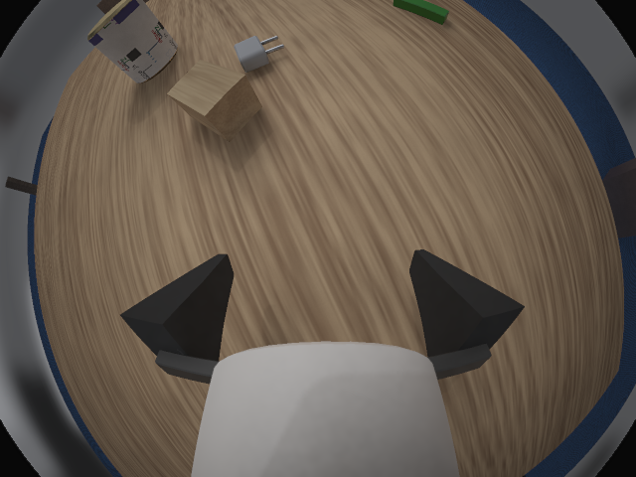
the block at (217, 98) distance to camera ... 5 inches.
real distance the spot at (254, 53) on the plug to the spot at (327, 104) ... 3 inches.
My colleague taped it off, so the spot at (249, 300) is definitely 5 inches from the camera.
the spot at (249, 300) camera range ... 5 inches.
